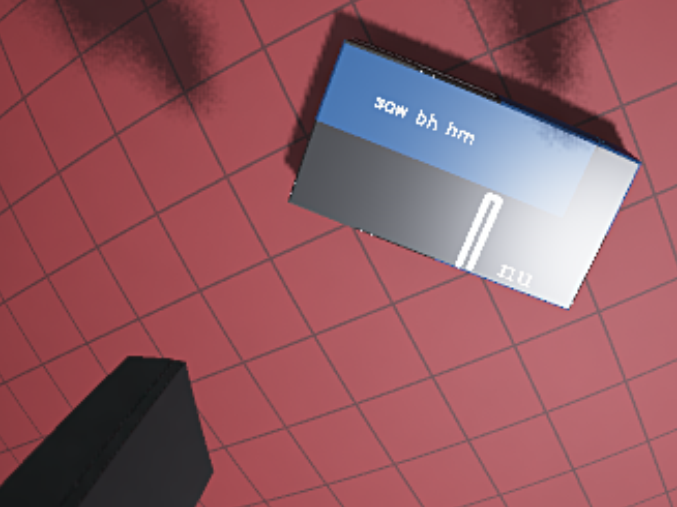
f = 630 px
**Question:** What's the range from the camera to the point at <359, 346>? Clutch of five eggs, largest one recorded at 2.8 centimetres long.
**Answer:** Approx. 21.9 centimetres.

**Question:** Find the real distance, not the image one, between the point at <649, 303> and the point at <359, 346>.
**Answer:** Approx. 10.1 centimetres.

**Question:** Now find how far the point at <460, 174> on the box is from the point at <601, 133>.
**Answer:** Approx. 4.9 centimetres.

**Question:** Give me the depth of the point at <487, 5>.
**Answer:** Approx. 17 centimetres.

